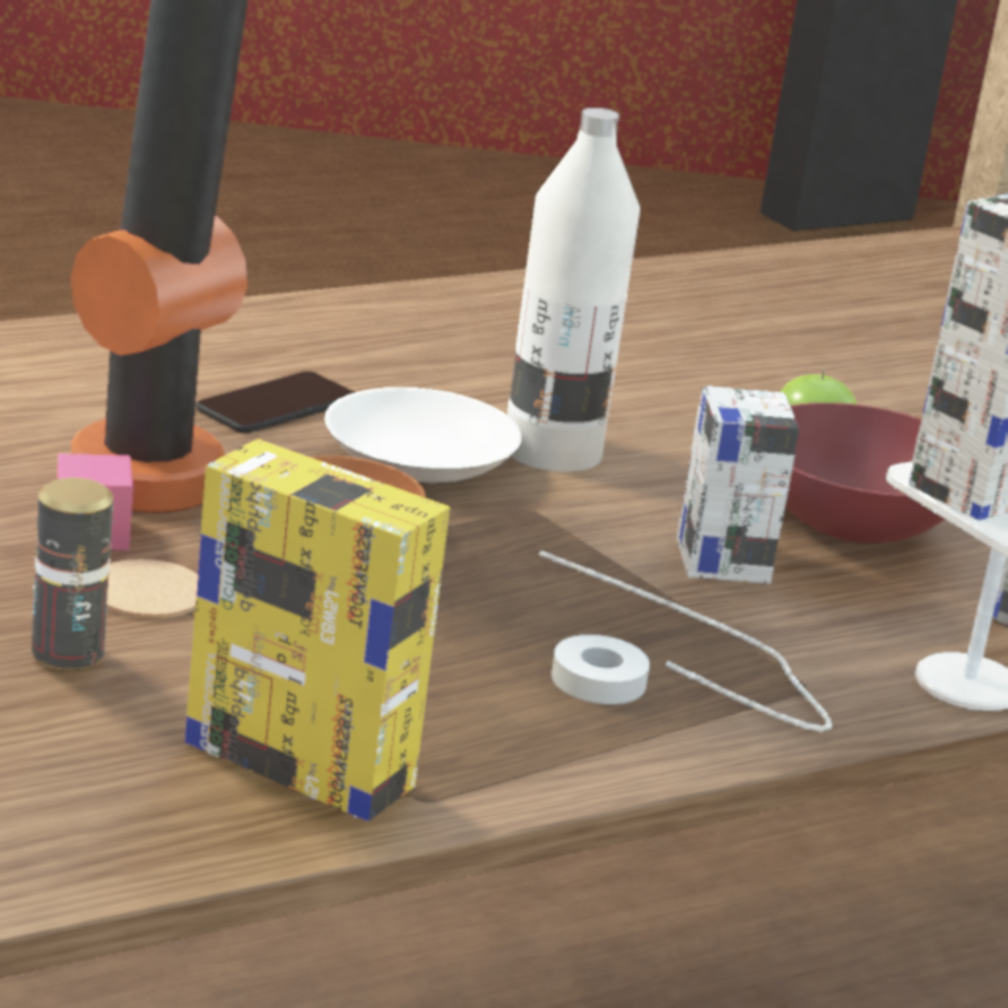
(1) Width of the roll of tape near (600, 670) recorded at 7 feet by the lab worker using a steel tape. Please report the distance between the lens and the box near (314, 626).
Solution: approximately 5.4 feet
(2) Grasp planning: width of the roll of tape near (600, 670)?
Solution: I think there's been a mix-up: it looks like 0.2 feet, not 7 feet.
